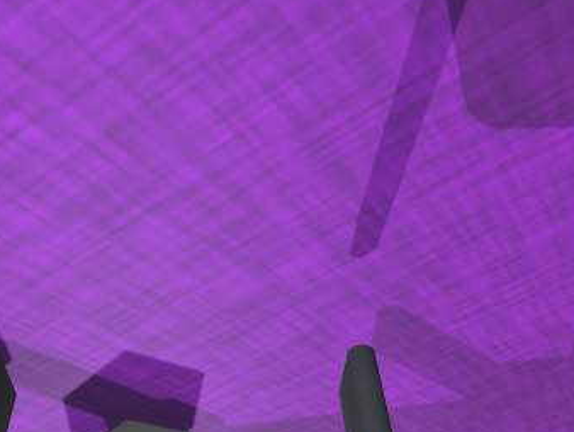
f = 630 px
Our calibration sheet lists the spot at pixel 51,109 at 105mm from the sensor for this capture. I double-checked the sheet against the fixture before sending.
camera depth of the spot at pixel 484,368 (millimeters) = 236
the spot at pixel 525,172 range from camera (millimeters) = 154
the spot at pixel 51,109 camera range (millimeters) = 105
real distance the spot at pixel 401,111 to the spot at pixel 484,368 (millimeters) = 139
